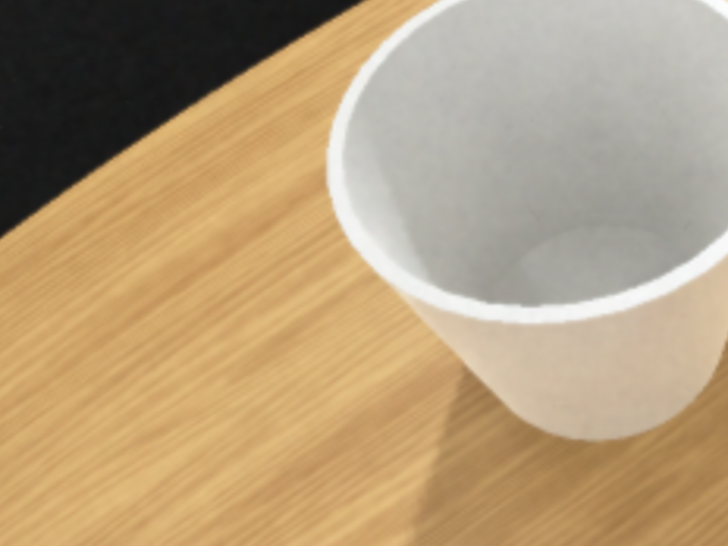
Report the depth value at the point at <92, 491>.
approx. 27.6 centimeters
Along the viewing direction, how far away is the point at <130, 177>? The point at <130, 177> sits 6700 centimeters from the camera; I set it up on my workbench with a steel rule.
About 33.6 centimeters, going by the photo. Is 6700 centimeters a typo?
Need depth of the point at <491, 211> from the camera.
approx. 25.4 centimeters
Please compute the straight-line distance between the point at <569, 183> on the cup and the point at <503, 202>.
approx. 1.8 centimeters
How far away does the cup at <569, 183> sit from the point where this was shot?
approx. 25.7 centimeters
